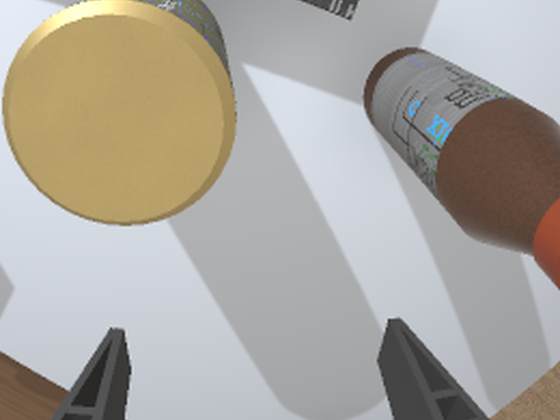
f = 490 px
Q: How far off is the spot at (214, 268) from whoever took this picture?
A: Around 29.9 centimetres
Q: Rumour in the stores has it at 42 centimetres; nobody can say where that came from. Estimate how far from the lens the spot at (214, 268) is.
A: Around 29.9 centimetres
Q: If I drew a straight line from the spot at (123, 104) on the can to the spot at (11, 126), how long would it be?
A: Around 3.7 centimetres
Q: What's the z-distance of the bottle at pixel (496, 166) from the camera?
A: Around 14.8 centimetres
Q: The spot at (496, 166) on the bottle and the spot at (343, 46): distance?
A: Around 12.3 centimetres
